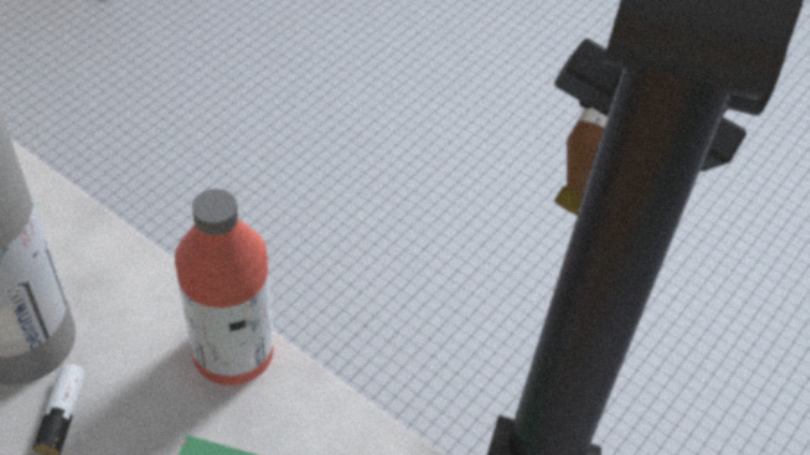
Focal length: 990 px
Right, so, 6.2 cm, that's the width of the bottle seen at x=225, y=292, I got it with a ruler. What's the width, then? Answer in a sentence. I'll go with the given 6.2 cm.
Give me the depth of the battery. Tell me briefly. 73.8 cm.
